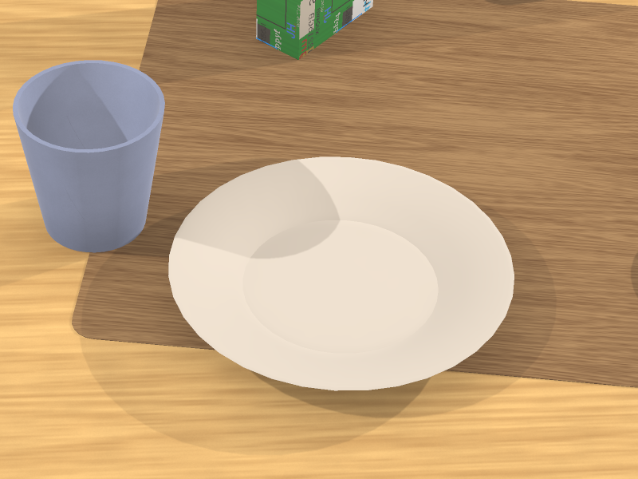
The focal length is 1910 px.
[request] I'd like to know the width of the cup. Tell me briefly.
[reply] 8 cm, roughly.
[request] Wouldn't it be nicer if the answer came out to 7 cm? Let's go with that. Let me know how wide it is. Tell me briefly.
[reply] 8 cm
